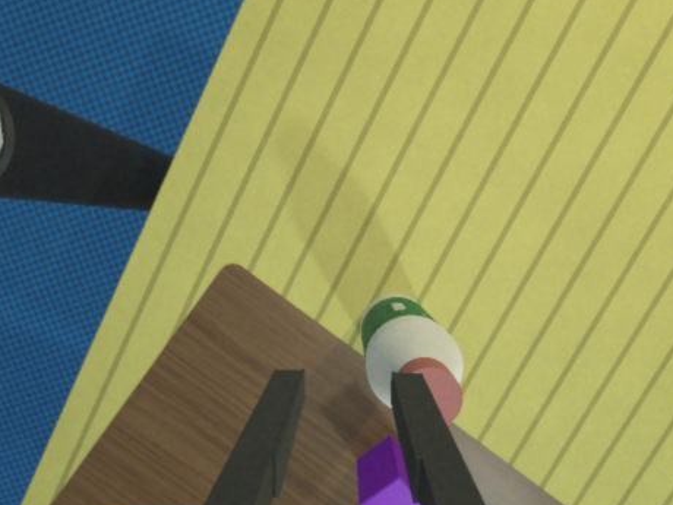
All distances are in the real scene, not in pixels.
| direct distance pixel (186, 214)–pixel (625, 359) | 366 mm |
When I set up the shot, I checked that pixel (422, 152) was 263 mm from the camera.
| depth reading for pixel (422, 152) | 263 mm |
